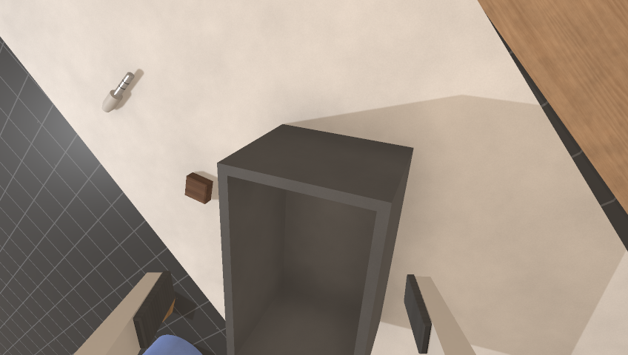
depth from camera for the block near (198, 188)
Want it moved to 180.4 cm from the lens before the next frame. 33.6 cm
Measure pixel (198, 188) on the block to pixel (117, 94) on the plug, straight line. 11.2 cm
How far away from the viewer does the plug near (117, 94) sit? 33.2 cm
